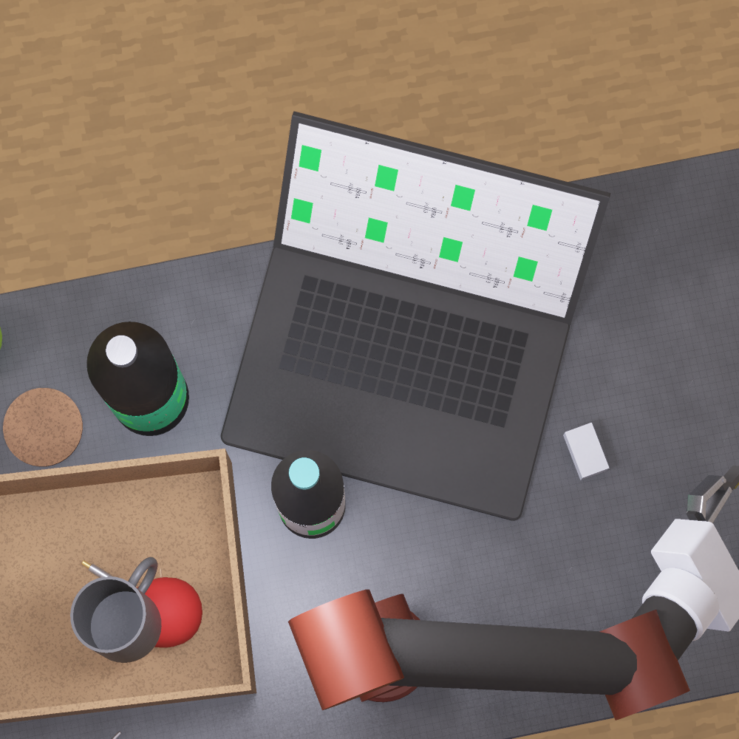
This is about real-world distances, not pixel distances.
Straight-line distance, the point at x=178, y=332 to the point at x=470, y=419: 1.1 ft.
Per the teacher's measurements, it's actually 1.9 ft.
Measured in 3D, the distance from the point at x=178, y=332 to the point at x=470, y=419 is 1.9 ft.
